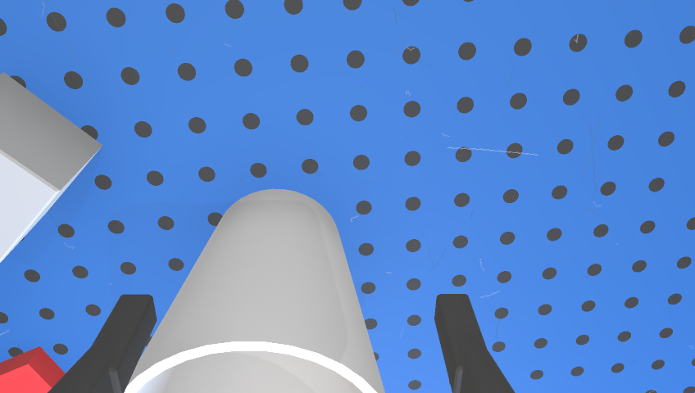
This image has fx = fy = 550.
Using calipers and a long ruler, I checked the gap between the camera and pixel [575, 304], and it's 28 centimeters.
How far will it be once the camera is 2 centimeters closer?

Going by the figure you gave, it's 26 centimeters.

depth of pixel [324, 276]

The camera is 18.3 centimeters from pixel [324, 276].

